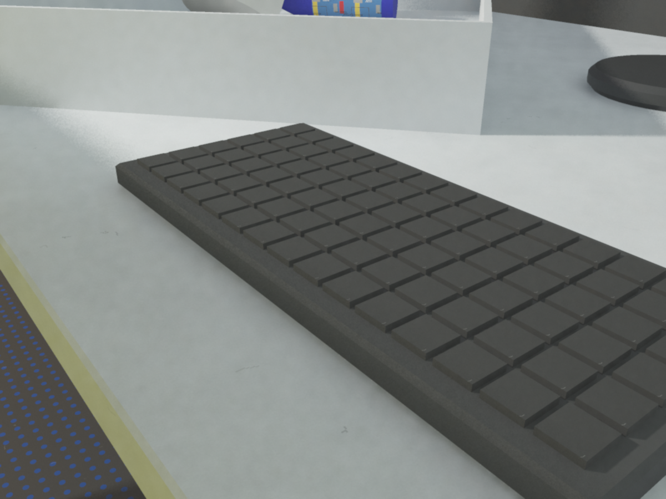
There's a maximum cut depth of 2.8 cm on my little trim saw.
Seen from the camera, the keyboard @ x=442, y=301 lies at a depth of 23.3 cm.
